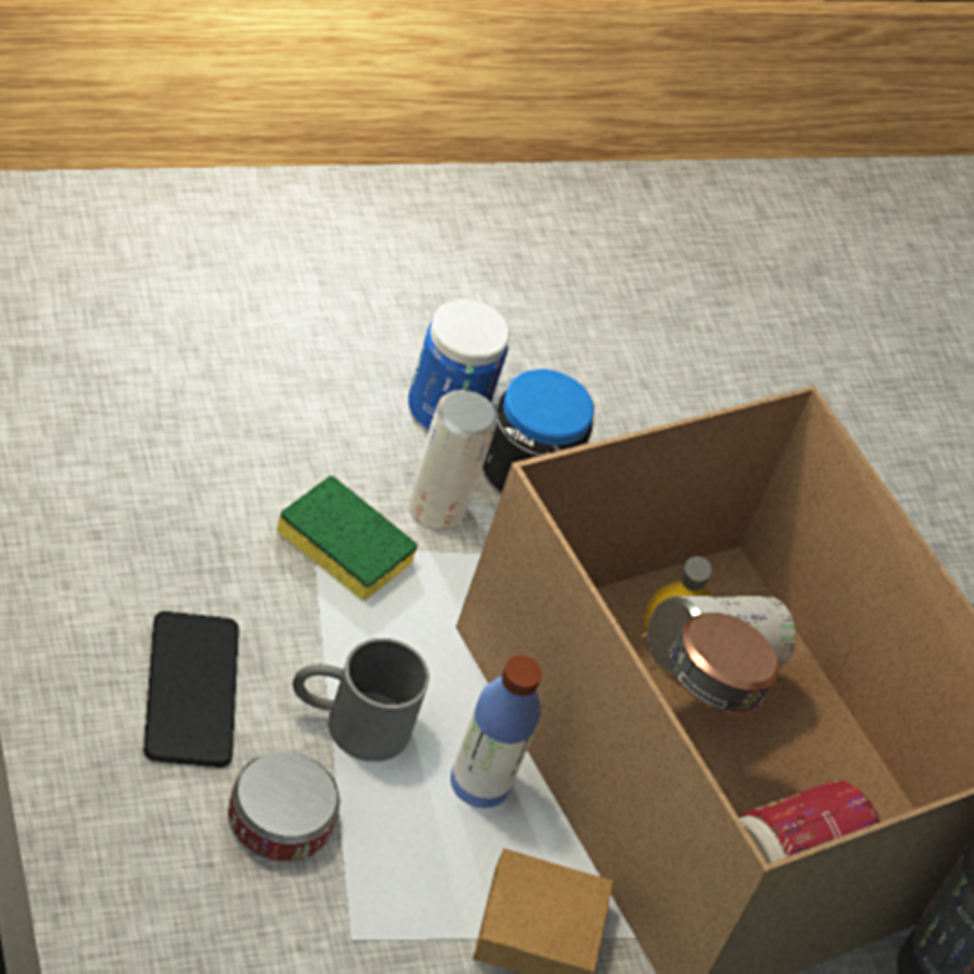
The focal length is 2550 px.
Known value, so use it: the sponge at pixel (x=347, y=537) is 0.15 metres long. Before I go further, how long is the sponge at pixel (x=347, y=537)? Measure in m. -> 0.15 metres.
